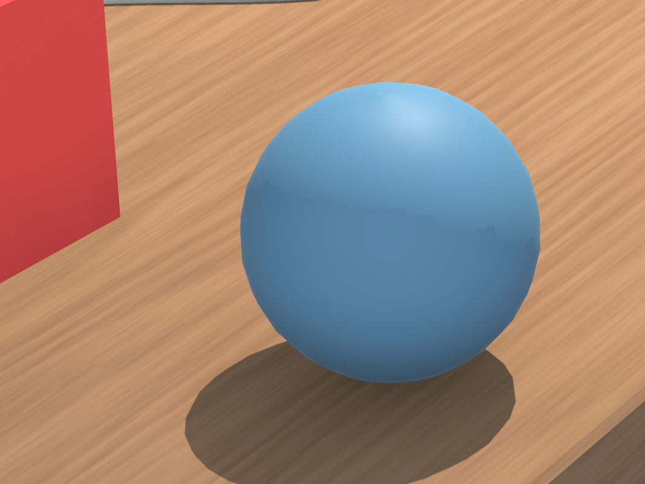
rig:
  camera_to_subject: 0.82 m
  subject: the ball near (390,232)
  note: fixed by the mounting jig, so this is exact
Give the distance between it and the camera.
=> 0.82 m
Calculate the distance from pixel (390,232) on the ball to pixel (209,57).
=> 0.266 m
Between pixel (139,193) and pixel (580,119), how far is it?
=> 0.136 m
